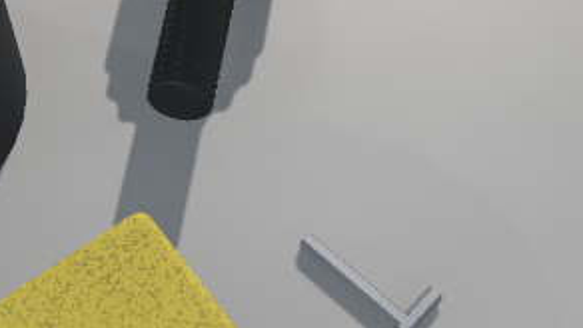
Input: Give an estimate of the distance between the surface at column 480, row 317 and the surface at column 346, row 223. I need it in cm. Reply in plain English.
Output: The direct distance between the surface at column 480, row 317 and the surface at column 346, row 223 works out to 3.8 centimeters.
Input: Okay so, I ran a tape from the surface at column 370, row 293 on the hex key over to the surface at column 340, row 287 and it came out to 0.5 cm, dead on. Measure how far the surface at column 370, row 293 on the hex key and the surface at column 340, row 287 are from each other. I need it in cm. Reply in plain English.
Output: Between the surface at column 370, row 293 on the hex key and the surface at column 340, row 287, the distance is 0.5 centimeters.
